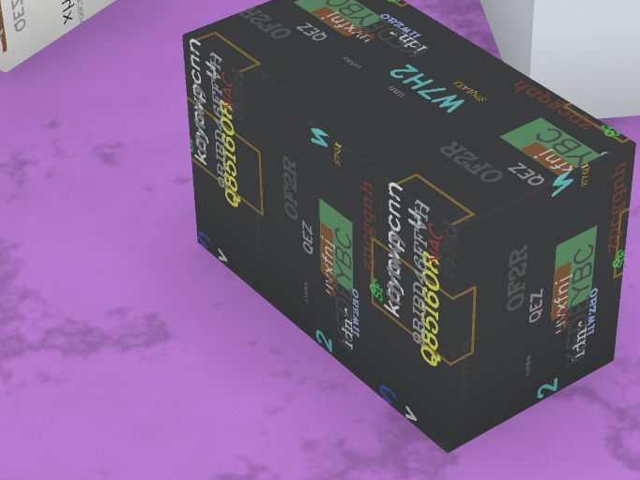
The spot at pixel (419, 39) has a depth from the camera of 53.6 centimeters.
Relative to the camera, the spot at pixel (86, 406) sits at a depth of 52.8 centimeters.
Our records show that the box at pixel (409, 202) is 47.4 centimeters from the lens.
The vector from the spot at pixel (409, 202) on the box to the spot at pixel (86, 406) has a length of 12 centimeters.
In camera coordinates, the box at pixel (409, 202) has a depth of 47.4 centimeters.
